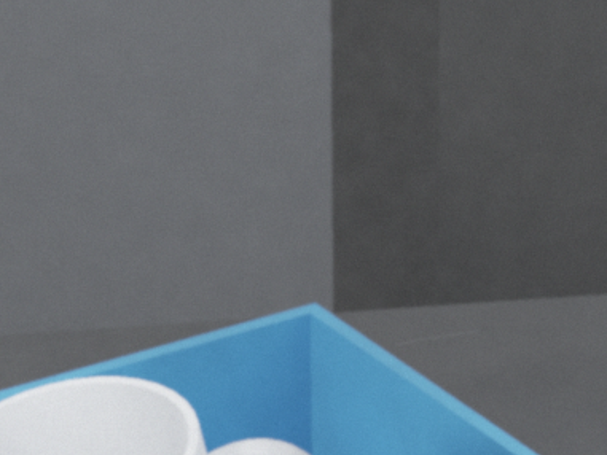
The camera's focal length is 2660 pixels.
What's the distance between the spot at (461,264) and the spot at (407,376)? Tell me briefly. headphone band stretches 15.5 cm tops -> It comes to 76.8 cm.
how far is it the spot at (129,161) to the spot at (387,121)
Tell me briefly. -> Looks like 124.5 cm.
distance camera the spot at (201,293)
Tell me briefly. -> The spot at (201,293) sits about 284 cm away.
